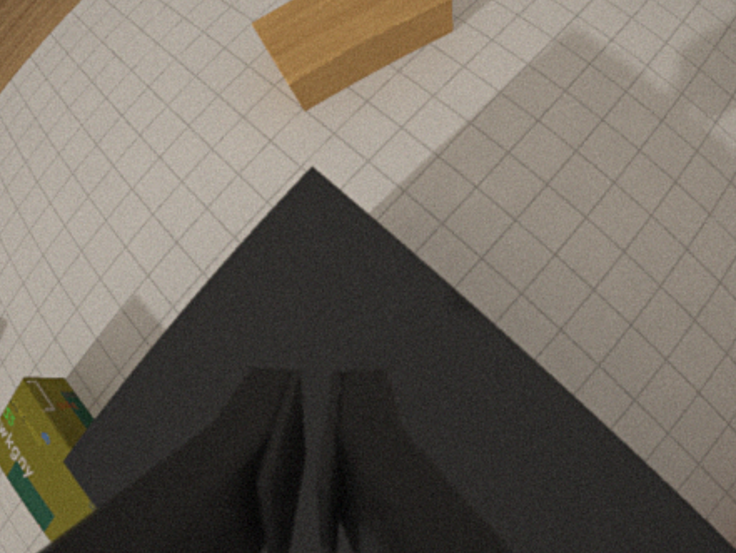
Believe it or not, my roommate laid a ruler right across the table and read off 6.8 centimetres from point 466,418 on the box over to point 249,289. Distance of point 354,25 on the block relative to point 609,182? about 12.6 centimetres
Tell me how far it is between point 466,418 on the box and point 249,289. 6.8 centimetres
